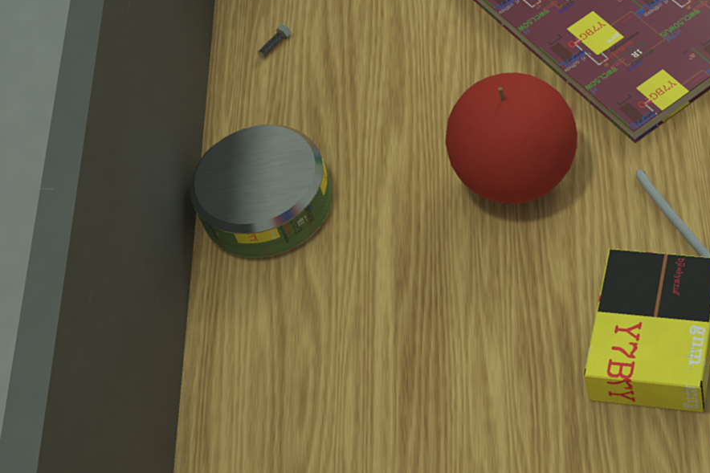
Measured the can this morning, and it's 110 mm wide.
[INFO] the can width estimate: 110 mm
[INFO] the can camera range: 1371 mm
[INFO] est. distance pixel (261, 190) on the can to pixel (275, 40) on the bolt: 203 mm
